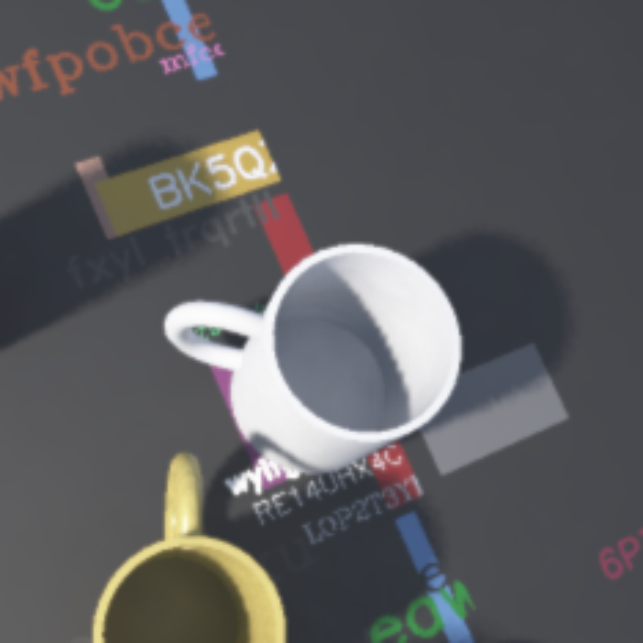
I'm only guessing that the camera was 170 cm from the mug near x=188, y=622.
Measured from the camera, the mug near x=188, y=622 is 42.9 cm away.
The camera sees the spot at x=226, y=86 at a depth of 51 cm.
